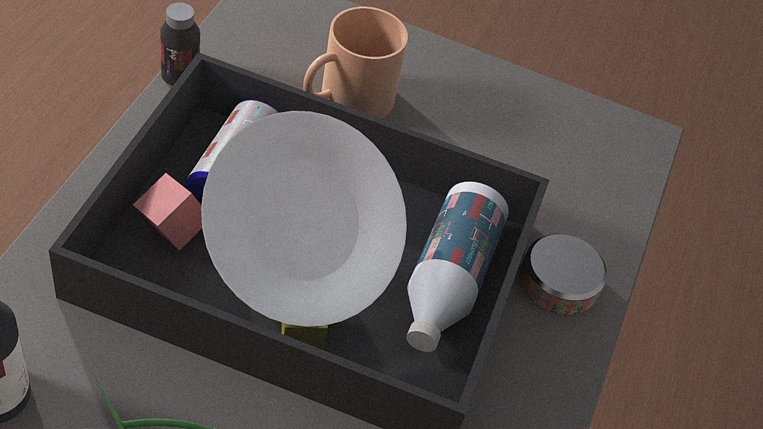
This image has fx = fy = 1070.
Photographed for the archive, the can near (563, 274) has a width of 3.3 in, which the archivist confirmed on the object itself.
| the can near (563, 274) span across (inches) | 3.3 |
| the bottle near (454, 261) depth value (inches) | 40.8 |
